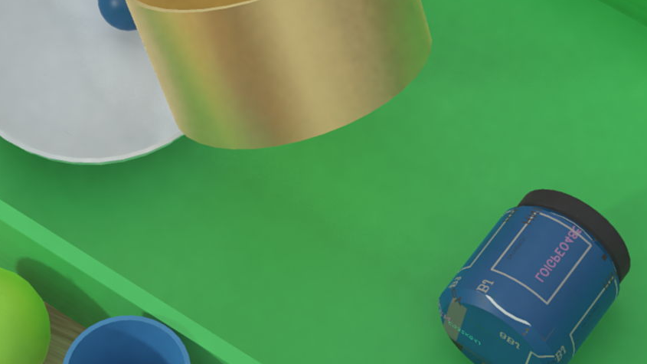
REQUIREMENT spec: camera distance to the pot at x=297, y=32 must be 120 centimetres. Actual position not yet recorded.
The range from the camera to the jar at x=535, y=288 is 150 centimetres.
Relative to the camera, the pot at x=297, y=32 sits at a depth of 147 centimetres.
